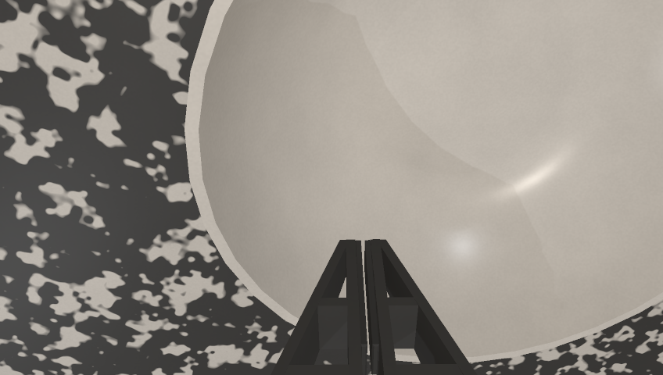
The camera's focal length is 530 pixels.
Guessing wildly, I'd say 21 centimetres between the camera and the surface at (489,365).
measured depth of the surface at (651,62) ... 15.4 centimetres
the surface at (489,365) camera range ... 25.1 centimetres
